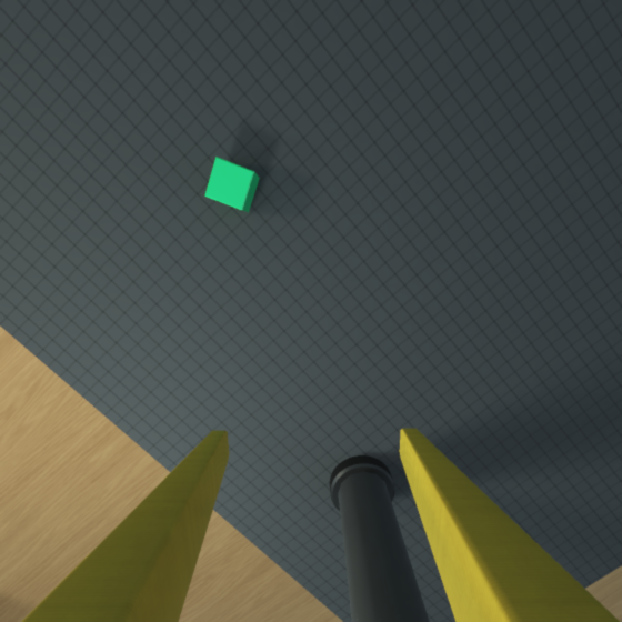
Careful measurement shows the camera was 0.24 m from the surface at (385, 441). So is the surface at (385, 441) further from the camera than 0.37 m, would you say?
Nope
